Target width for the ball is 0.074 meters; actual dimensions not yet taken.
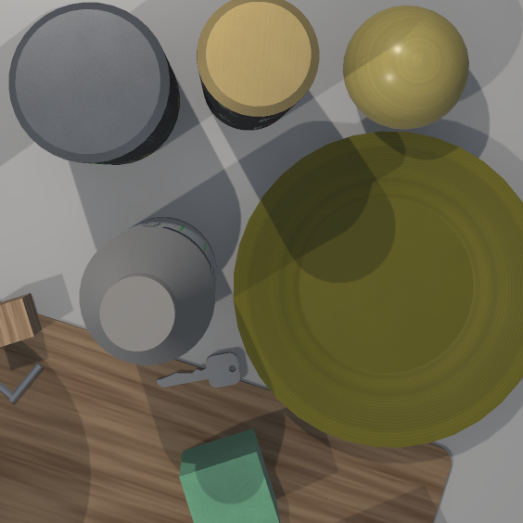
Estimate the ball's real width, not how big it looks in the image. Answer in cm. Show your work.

Distance ≈ 45.9 cm
Edges: (343, 67), (468, 67)
Span in pixels = 468 - 343 = 125 px
Focal length ≈ 880 px
Physical span = distance · span in pixels / focal length = 45.9 · 125 / 880 = 6.5 cm
